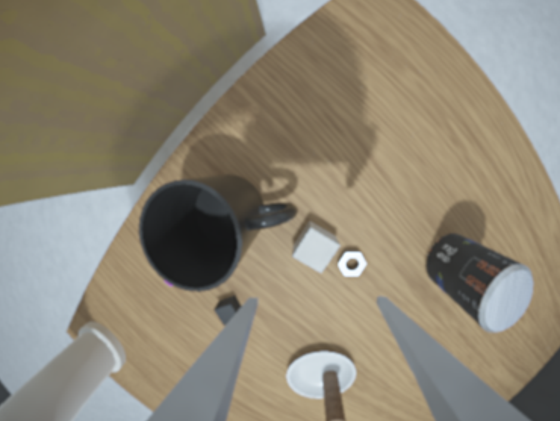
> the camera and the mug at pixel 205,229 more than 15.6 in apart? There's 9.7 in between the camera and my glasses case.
No
